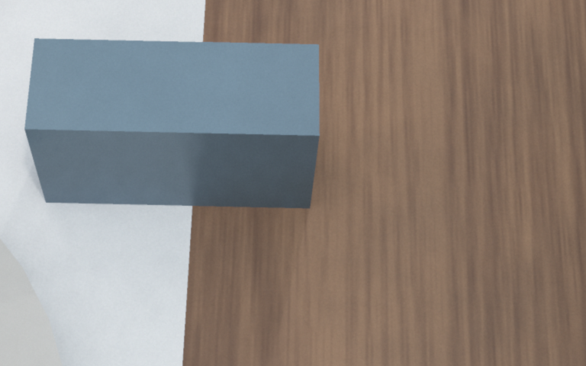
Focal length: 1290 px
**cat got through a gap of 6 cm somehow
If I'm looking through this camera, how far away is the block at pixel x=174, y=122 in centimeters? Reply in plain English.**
Close to 38.2 cm.

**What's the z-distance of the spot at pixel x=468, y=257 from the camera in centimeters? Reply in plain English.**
It's about 42.1 cm away.

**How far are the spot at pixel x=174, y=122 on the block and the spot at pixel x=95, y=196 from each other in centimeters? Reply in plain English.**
Estimated: 5.2 cm.

